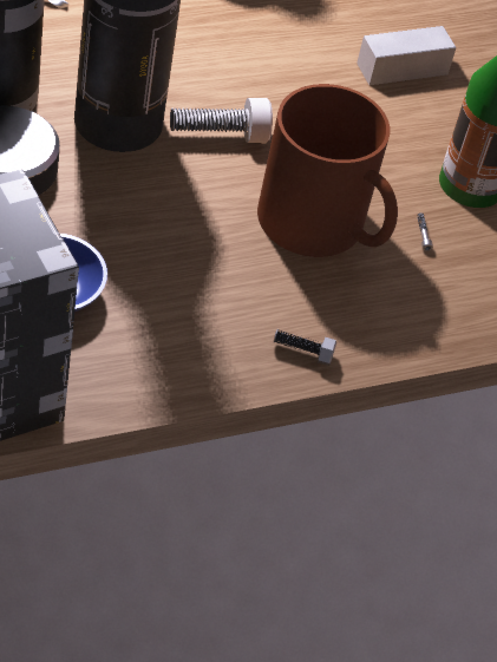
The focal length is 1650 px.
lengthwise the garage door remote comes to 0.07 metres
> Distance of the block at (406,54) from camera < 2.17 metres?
yes
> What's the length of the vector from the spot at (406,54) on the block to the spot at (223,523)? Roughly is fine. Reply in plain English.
That's roughly 0.78 metres.
